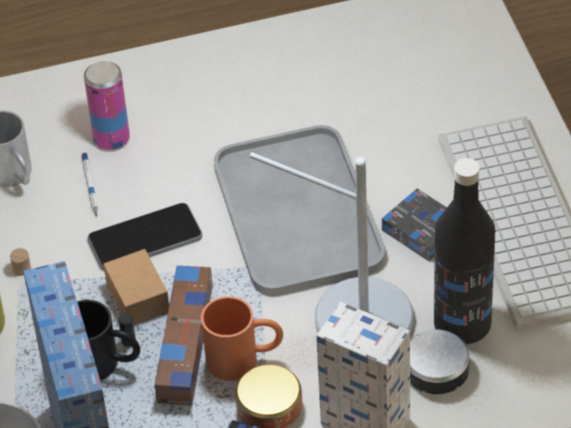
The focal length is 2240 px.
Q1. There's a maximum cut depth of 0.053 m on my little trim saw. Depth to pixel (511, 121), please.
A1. 3.16 m

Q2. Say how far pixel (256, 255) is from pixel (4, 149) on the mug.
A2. 0.38 m

